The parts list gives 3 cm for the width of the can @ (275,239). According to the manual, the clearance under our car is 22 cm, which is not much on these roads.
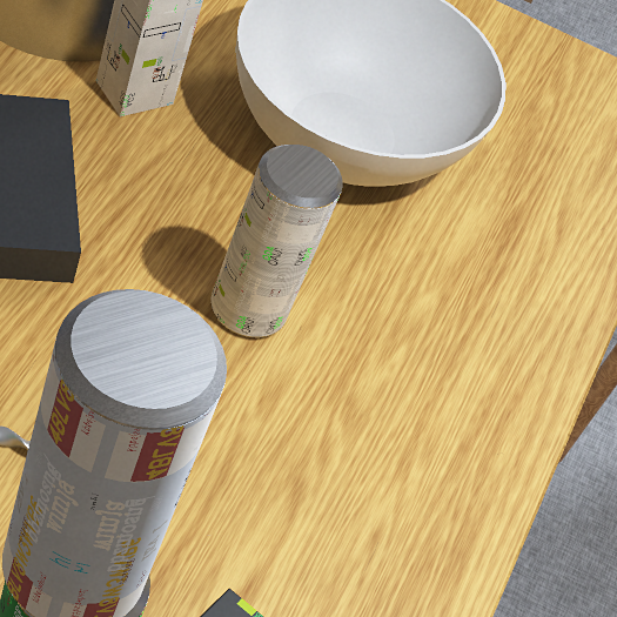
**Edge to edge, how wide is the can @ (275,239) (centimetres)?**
3 cm

